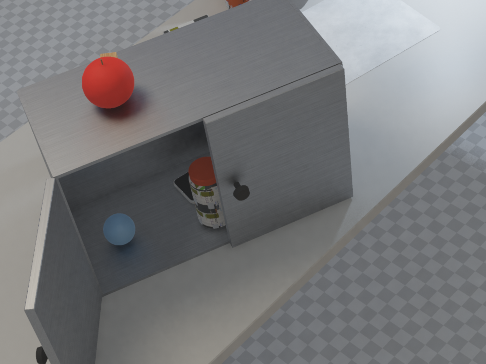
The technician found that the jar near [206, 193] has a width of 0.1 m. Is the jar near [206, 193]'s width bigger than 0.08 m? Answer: Yes.
